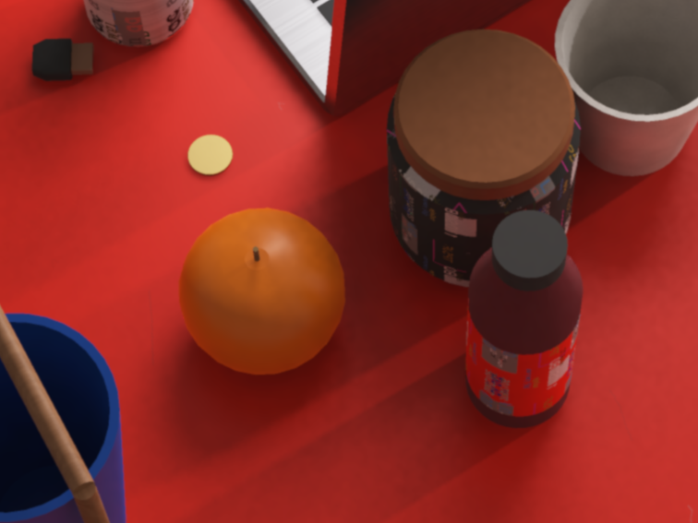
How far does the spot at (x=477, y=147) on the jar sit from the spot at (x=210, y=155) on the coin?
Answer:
16.8 centimeters
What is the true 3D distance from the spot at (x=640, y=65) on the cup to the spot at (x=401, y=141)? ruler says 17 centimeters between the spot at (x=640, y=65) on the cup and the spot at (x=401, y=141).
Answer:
17 centimeters
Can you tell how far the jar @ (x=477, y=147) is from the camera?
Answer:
105.2 centimeters
